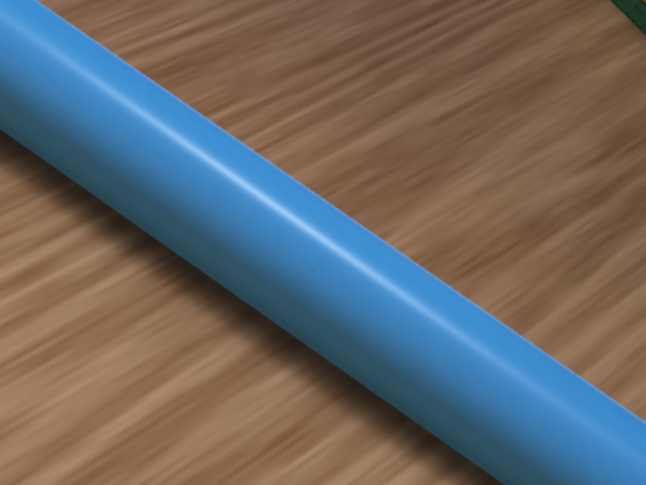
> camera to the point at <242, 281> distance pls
Approx. 46.8 cm
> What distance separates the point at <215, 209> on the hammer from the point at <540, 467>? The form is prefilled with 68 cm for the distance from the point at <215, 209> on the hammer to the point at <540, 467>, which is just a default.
Approx. 7.7 cm
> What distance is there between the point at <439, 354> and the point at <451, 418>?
Approx. 1.2 cm
